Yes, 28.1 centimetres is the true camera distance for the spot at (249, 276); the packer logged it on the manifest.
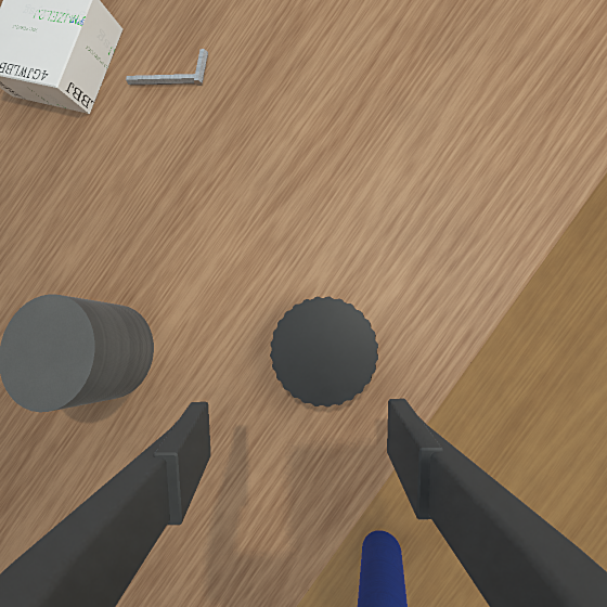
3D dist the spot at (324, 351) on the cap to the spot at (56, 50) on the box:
36.3 centimetres
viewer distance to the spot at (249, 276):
28.1 centimetres
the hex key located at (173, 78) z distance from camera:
31.5 centimetres
